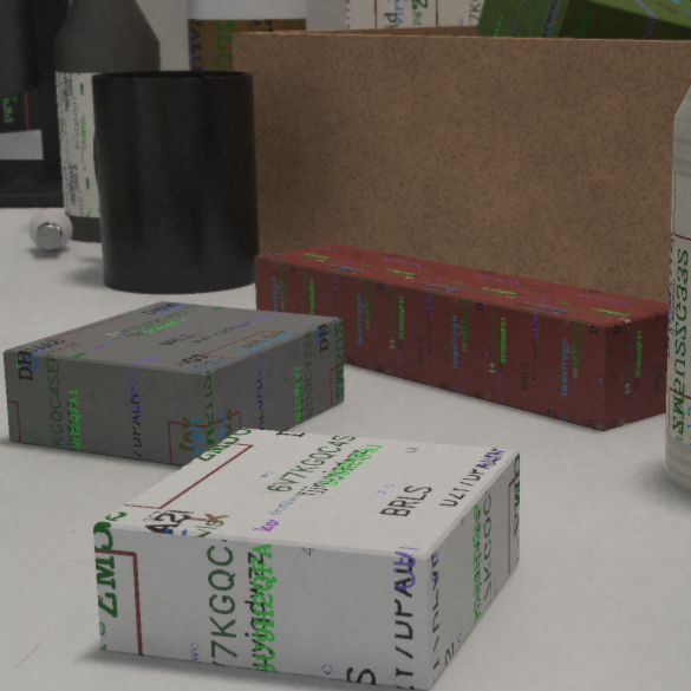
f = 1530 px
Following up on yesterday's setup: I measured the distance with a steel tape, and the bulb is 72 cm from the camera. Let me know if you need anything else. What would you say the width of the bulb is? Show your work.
Distance ≈ 72.0 cm (your figure)
Edges: (28, 230), (71, 230)
Apparent size = 71 − 28 = 43 px
Physical size = distance × apparent size / focal length = 72.0 × 43 / 1530 = 2.0 cm
